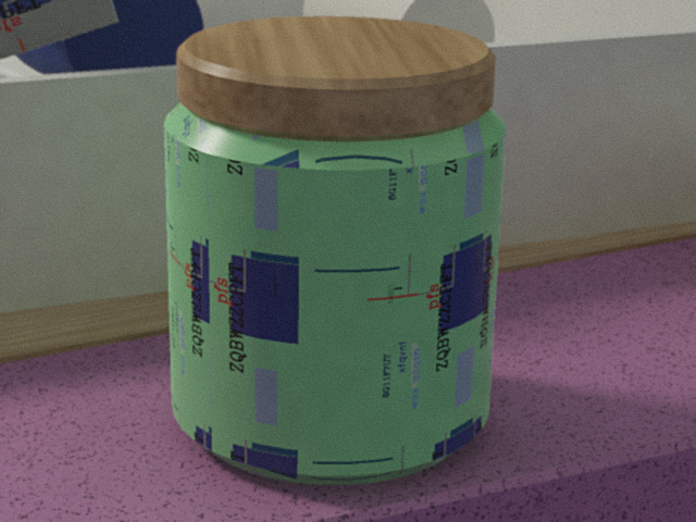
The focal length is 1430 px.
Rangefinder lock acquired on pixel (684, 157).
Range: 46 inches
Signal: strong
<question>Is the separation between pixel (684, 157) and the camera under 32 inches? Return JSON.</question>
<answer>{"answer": false}</answer>
